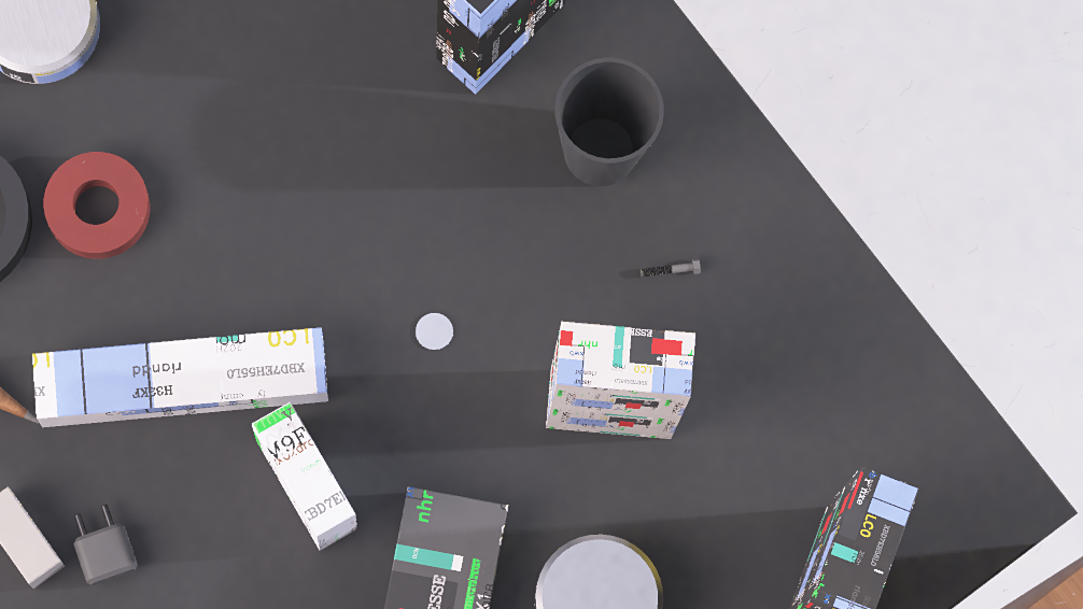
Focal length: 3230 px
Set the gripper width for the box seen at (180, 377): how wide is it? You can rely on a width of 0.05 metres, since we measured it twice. 0.05 metres.
